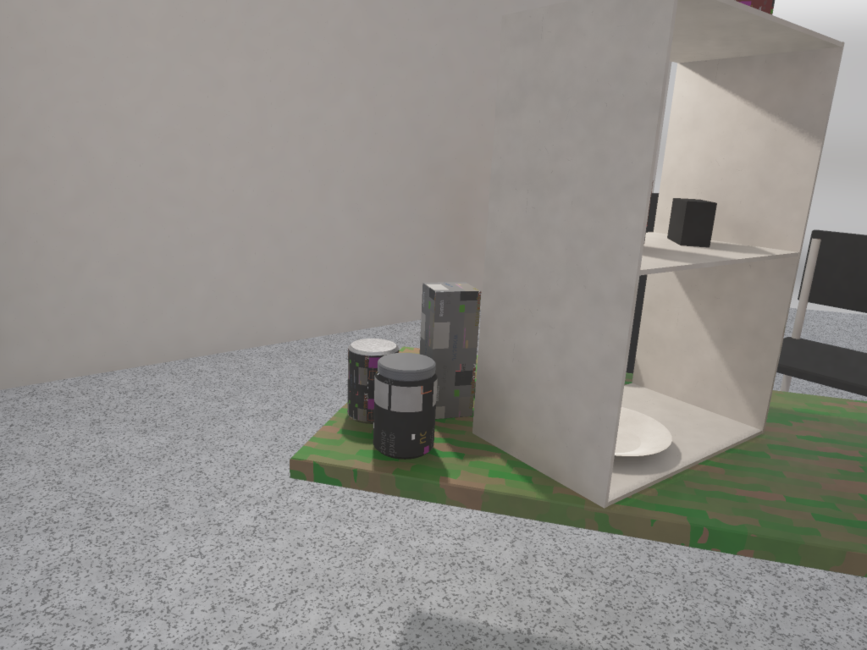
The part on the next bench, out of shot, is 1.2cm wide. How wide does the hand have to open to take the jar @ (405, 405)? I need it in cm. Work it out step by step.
Depth ≈ 78.1 cm
Edges: (374, 405), (435, 406)
Size in the image = √((435 - 374)² + (406 - 405)²) = 61 px
Focal length ≈ 610 px
True size = depth × size in the image / focal length = 78.1 × 61 / 610 = 7.8 cm
